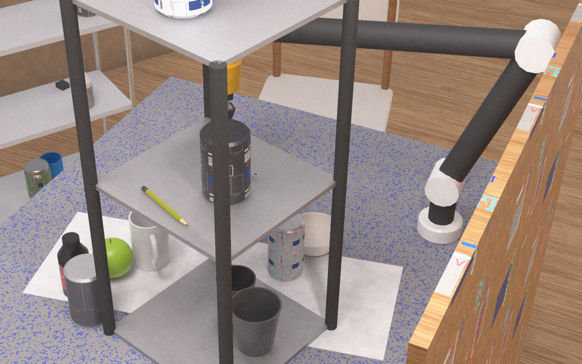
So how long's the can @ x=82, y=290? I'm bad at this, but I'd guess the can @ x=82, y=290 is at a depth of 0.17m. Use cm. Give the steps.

Depth ~ 163.0 cm
Endpoints: (77, 255), (86, 326)
Span in pixels = sqrt((86 - 77)**2 + (326 - 255)**2) = 72 px
Focal length ~ 950 px
Real span = depth * span in pixels / focal length = 163.0 * 72 / 950 = 12.4 cm
